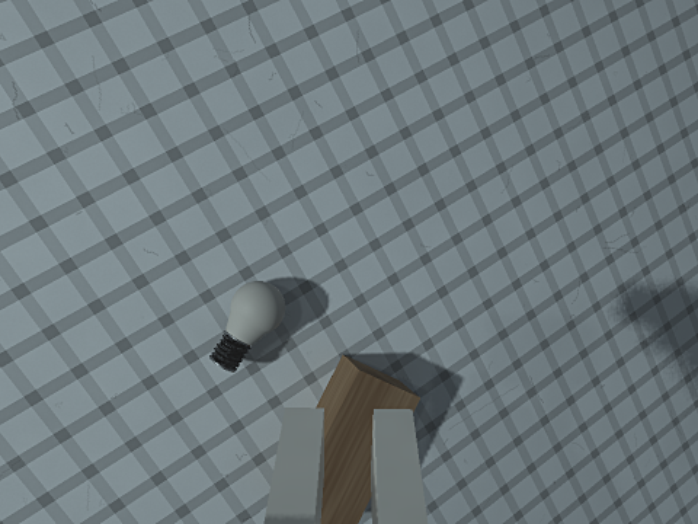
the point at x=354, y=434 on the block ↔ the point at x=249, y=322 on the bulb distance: 0.07 meters.
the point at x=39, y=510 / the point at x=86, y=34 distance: 0.201 meters.
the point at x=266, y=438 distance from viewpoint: 0.259 meters.
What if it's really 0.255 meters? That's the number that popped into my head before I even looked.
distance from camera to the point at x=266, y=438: 0.259 meters.
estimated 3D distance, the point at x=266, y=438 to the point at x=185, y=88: 0.165 meters.
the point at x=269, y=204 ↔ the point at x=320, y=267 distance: 0.038 meters.
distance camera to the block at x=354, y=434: 0.242 meters.
